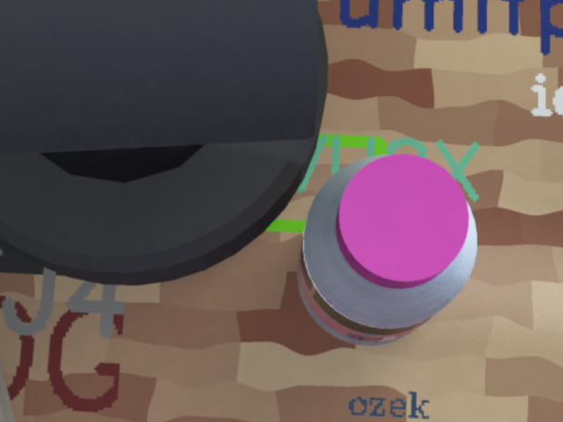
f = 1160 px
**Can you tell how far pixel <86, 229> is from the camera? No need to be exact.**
32 cm

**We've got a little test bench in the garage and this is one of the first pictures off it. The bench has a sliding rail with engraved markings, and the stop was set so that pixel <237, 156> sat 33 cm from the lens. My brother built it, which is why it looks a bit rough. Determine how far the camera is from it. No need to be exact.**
33 cm

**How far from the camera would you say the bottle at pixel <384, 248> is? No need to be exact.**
27 cm

